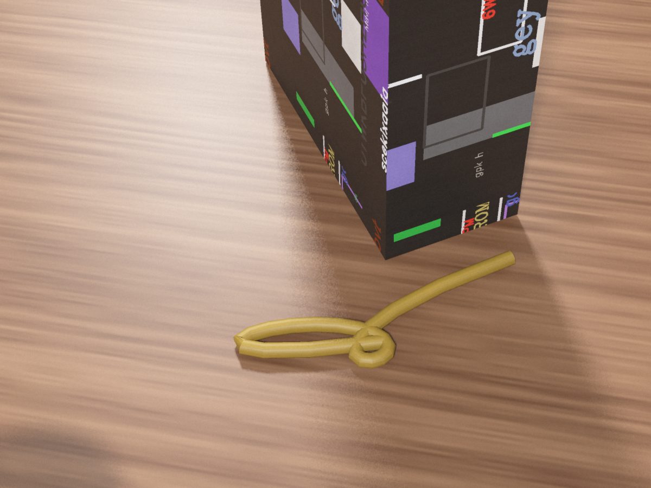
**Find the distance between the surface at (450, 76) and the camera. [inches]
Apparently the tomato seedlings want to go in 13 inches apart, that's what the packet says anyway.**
16.9

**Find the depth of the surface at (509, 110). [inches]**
18

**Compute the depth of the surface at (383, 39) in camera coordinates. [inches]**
16.1

